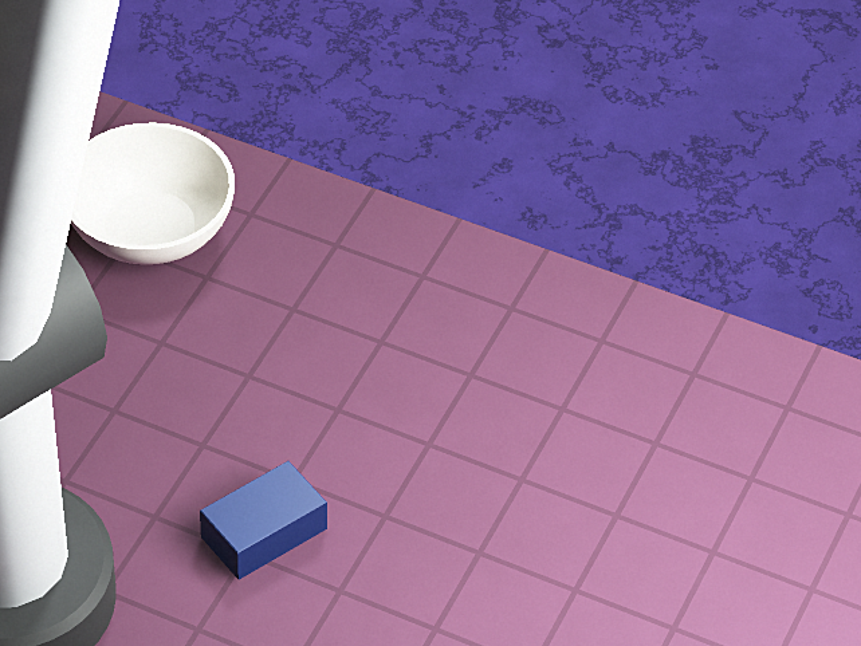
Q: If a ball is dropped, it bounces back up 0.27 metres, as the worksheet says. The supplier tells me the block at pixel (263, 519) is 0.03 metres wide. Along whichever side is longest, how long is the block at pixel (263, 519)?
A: 0.05 metres
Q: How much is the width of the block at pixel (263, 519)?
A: 0.03 metres
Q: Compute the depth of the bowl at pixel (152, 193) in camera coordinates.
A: 1.35 metres
